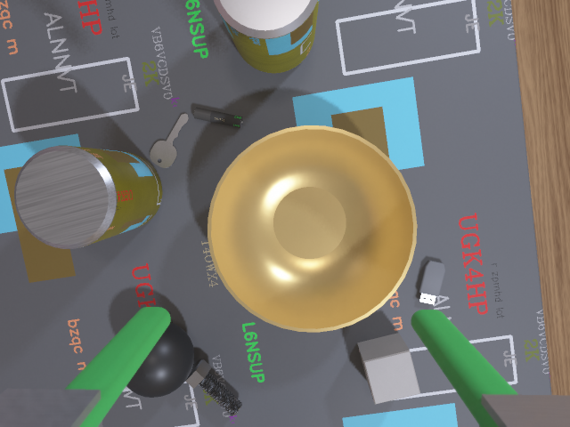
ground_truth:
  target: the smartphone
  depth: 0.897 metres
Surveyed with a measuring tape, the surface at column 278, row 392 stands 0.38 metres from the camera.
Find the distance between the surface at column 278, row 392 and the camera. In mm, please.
380 millimeters

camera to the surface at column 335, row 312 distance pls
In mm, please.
333 millimeters

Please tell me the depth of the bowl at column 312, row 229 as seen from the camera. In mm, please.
360 millimeters

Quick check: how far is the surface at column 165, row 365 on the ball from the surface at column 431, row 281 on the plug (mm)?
228 millimeters

